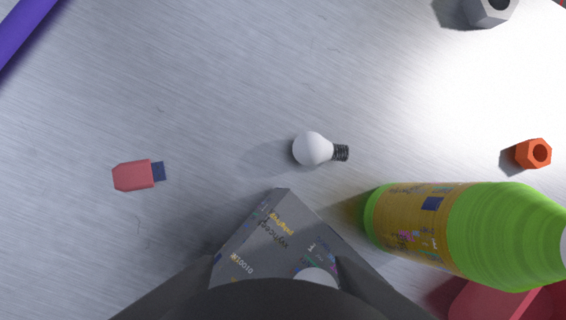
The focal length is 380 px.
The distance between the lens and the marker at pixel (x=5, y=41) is 24 cm.
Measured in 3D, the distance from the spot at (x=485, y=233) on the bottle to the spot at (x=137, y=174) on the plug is 21.7 cm.
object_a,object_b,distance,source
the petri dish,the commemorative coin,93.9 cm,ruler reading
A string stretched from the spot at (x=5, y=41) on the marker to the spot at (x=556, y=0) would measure 173.8 cm.
